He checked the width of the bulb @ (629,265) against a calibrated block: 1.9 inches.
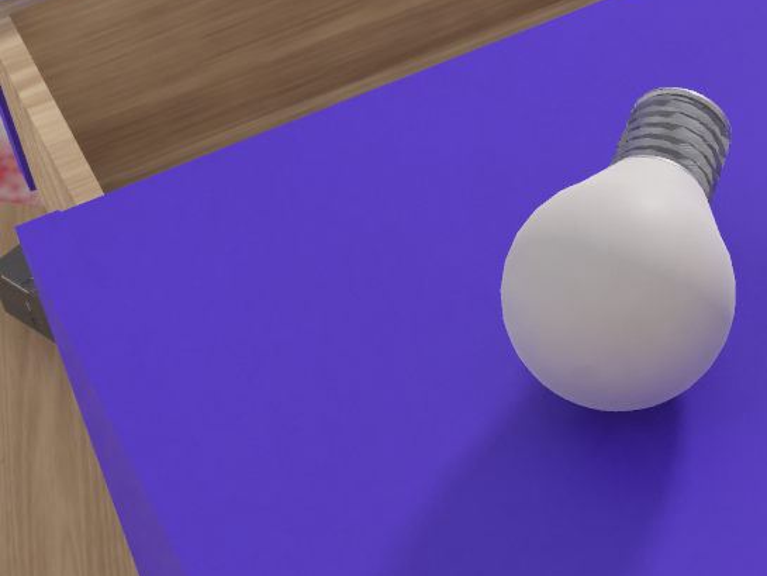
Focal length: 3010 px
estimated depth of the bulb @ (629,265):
25.8 inches
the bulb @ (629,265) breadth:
1.9 inches
